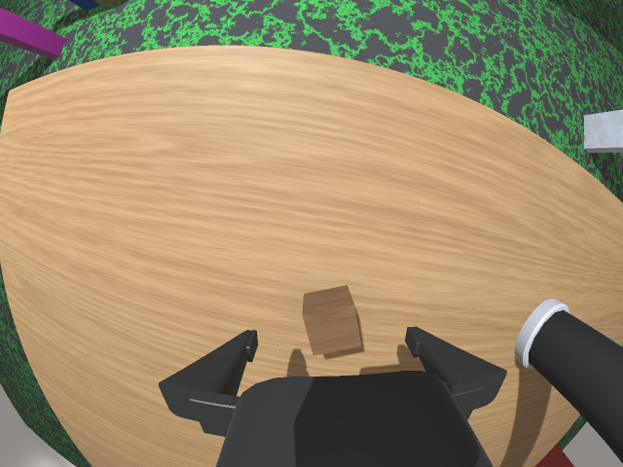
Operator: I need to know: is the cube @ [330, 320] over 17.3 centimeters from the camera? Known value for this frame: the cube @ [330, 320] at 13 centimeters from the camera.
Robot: no
